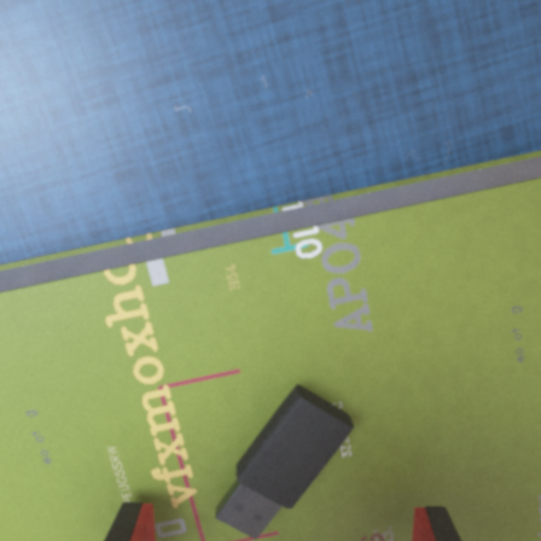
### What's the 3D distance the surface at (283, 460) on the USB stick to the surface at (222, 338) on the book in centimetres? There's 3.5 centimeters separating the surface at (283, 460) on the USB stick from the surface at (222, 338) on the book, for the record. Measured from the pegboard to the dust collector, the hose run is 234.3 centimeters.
3.5 centimeters

